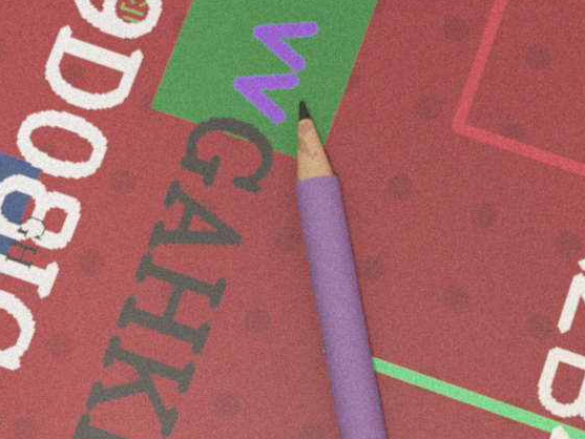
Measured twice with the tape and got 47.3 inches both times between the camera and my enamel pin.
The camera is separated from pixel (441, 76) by 10.7 inches.
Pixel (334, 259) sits 10.1 inches from the camera.
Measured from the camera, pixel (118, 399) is 10.2 inches away.
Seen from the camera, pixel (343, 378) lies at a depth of 9.9 inches.
